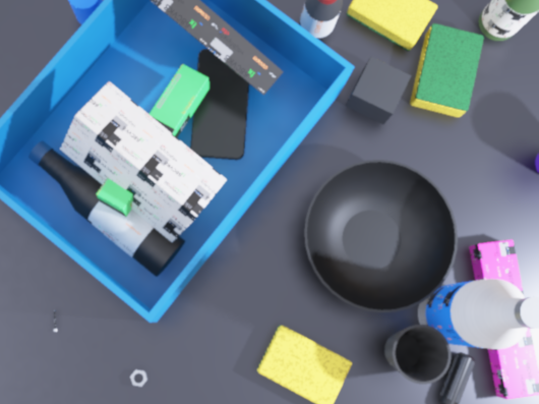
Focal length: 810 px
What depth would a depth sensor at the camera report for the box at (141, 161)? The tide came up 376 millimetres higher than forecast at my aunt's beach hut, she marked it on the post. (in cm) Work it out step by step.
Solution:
True span ≈ 8.9 cm
Edge pixels: (120, 185), (166, 129)
Span in pixels = √((166 − 120)² + (185 − 129)²) = 72 px
Distance from the camera = focal length × true span / span in pixels = 810 × 8.9 / 72 = 100.1 cm
